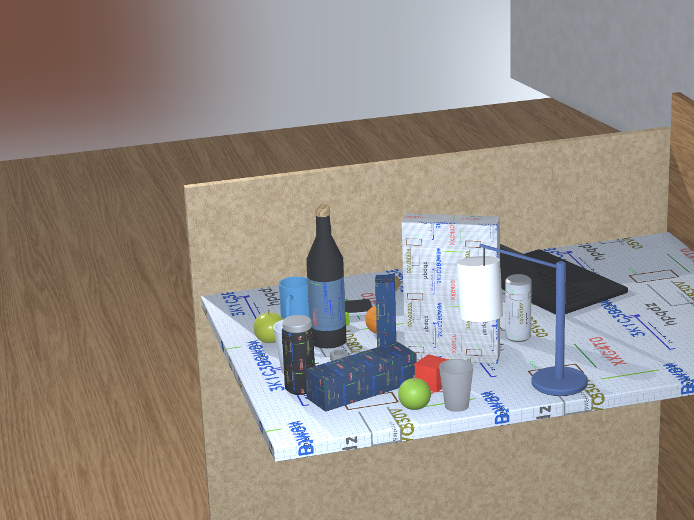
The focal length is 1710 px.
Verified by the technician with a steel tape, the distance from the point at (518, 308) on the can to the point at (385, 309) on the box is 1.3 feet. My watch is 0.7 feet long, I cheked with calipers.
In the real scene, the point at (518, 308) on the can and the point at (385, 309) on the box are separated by 1.3 feet, point to point.
